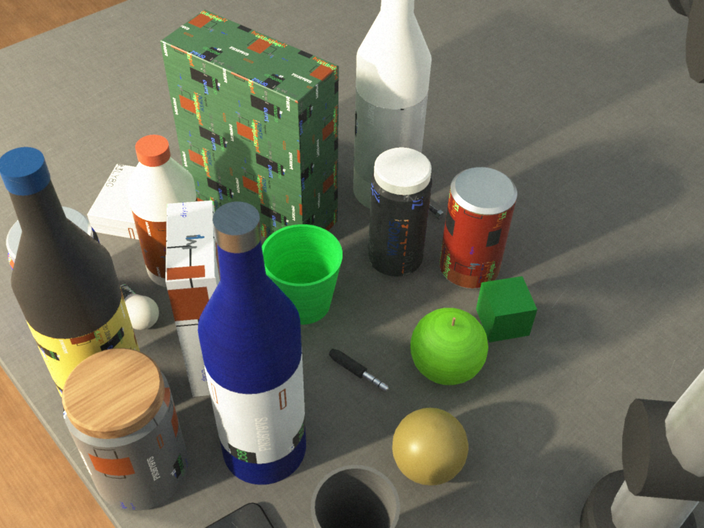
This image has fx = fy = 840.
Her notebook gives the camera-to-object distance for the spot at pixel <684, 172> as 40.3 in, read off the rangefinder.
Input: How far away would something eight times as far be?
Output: 322.4 in.
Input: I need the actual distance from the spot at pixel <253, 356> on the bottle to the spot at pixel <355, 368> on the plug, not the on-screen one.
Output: 9 in.
